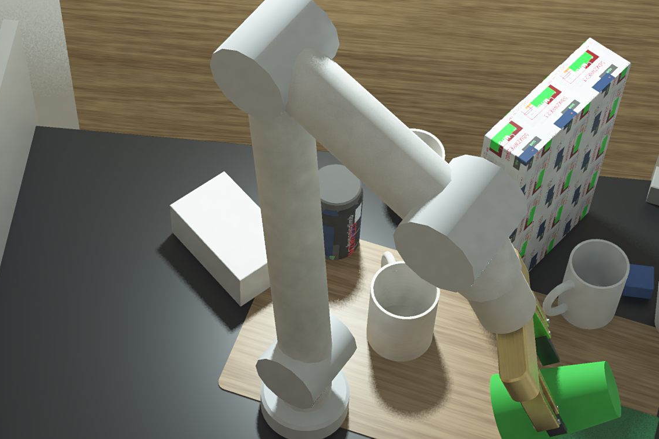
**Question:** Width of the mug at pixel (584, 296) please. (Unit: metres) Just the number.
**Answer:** 0.07

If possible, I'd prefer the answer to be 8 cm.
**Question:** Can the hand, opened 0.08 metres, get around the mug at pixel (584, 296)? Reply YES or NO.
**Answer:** YES

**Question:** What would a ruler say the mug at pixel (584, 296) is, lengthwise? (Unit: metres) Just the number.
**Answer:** 0.11

